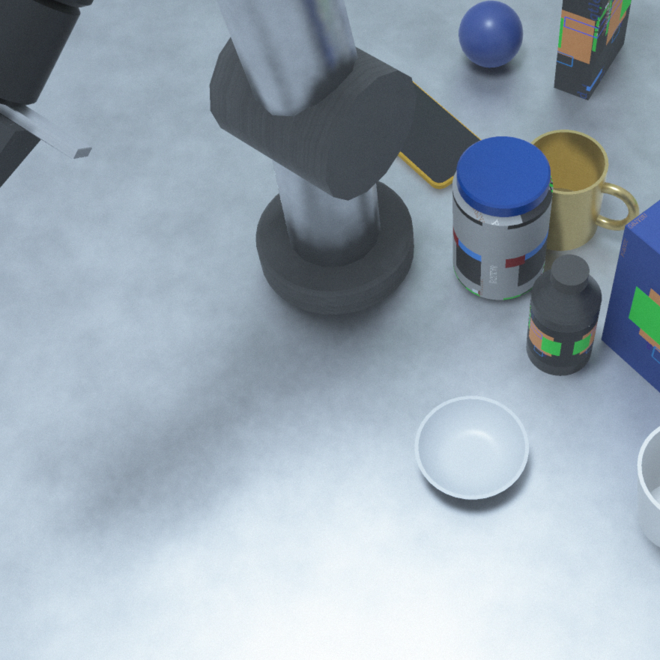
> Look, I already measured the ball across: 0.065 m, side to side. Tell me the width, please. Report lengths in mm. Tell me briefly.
According to the information above, 65 millimeters.
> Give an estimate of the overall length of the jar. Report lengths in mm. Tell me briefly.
148 millimeters.
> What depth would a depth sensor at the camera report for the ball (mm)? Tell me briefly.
1085 millimeters.
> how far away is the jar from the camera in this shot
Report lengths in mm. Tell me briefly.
That's 879 millimeters.
